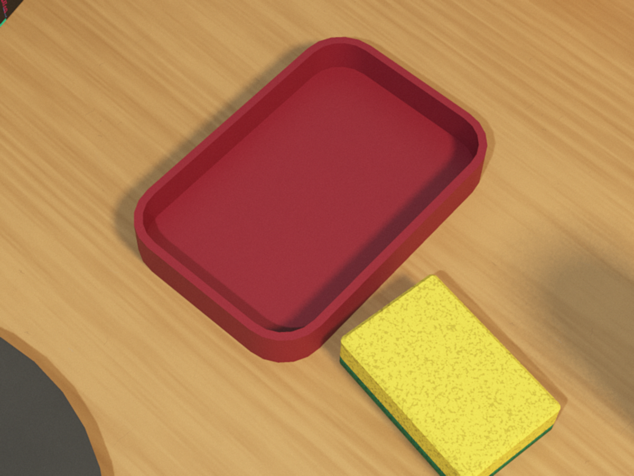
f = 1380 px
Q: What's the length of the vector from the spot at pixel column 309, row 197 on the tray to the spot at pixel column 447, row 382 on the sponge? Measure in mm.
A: 132 mm
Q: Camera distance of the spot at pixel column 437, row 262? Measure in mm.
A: 693 mm
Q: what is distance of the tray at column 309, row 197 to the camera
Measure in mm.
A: 708 mm
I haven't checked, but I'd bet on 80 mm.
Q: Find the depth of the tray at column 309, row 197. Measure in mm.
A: 708 mm
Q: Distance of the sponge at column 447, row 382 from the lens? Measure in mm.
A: 631 mm
